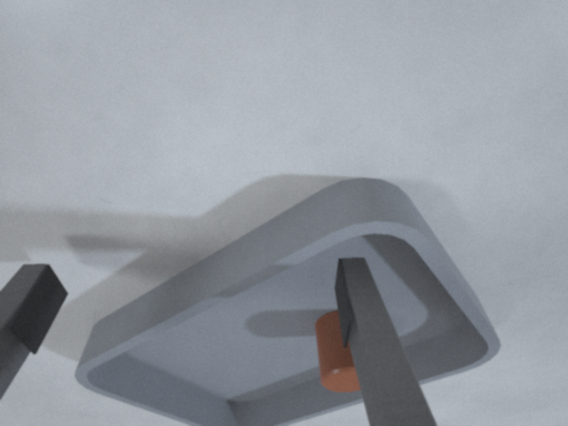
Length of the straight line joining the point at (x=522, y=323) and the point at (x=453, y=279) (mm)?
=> ~108mm
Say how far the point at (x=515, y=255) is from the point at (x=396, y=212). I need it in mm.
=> About 85mm, straight-line.
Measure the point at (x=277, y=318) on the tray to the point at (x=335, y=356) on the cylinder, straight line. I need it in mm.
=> ~37mm
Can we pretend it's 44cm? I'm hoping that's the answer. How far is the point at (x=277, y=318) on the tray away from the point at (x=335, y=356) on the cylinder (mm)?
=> My estimate is 37mm.
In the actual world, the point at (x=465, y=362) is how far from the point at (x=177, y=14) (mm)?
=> approx 204mm
